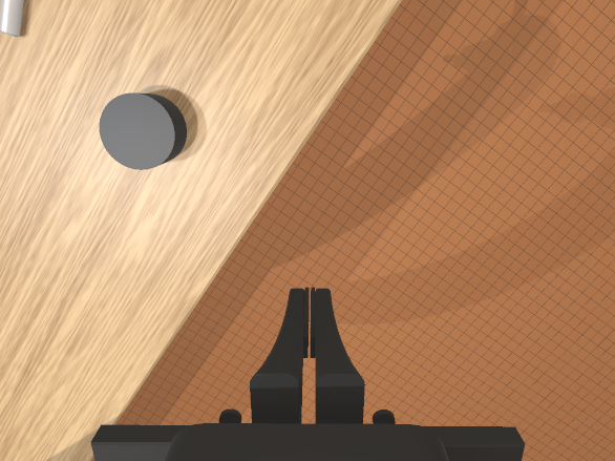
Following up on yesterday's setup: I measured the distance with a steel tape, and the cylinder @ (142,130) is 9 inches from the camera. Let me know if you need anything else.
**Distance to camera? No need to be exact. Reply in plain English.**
From what you told me, 9 inches.

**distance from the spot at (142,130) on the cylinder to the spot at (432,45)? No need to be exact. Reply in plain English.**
I get 39 inches.

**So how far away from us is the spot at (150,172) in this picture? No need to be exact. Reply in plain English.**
That's 10 inches.

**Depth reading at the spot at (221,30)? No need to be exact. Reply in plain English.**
That's 9 inches.

